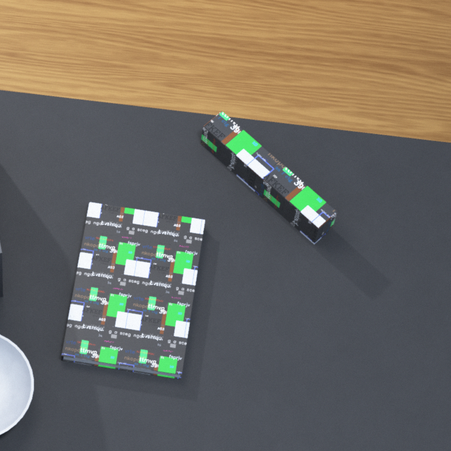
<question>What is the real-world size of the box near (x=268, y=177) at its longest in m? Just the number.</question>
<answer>0.21</answer>
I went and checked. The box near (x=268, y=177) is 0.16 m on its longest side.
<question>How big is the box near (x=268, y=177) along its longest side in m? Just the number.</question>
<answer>0.16</answer>
